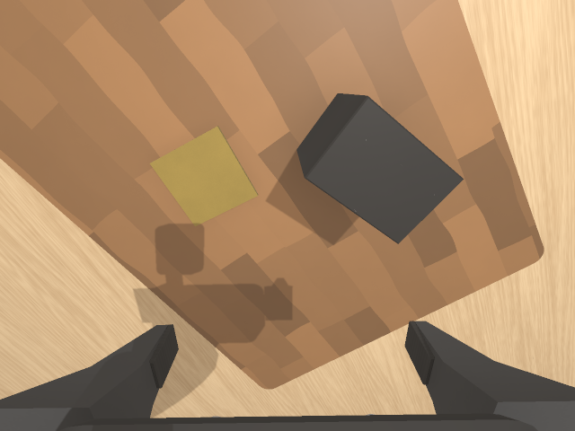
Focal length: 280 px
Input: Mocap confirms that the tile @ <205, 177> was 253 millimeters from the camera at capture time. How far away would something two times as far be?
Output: 506 millimeters
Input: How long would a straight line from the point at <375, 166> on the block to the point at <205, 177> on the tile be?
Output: approx. 153 millimeters
